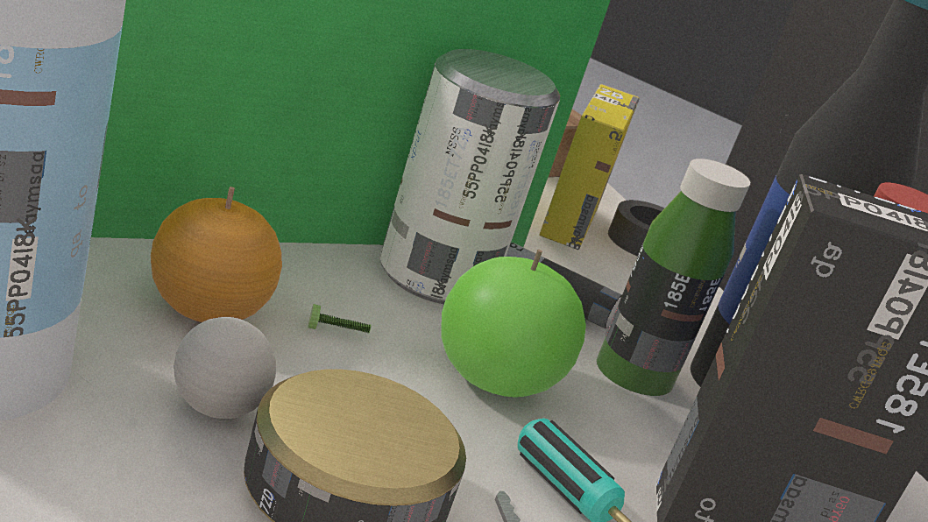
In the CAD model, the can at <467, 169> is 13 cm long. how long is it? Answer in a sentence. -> It's 13 cm long.
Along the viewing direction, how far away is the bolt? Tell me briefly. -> 59.6 cm.
